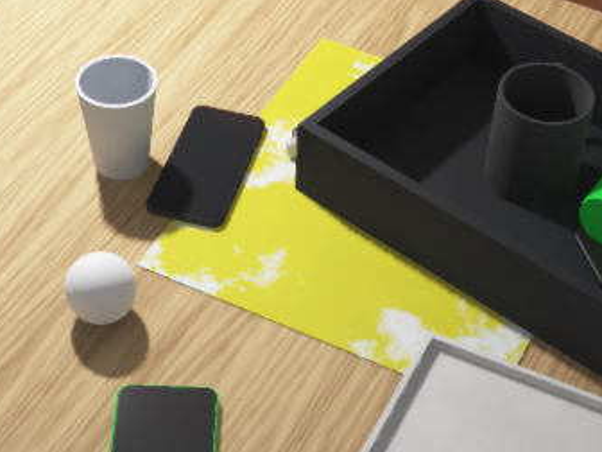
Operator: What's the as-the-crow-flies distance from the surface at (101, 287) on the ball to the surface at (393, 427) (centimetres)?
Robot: 24.7 centimetres
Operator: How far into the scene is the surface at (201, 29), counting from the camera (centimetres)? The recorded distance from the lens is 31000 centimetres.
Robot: I think there's been a mix-up: it looks like 143.2 centimetres, not 31000 centimetres.
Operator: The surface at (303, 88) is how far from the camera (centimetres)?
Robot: 137.2 centimetres
